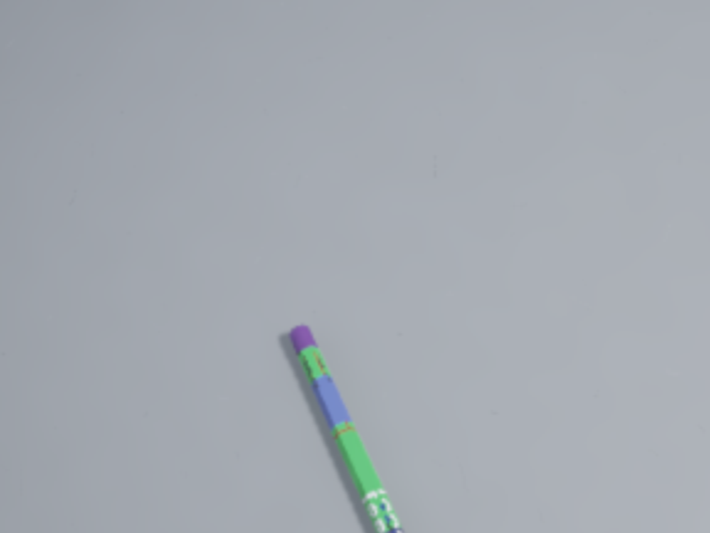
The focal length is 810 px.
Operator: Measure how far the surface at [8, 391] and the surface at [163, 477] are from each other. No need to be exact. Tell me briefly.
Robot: Somewhere around 9 centimeters.
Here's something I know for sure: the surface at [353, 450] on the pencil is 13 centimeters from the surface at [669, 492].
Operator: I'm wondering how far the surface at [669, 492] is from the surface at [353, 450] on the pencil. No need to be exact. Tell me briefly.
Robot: The answer is 13 centimeters.
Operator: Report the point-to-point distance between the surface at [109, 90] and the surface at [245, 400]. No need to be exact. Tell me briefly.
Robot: I get 23 centimeters.
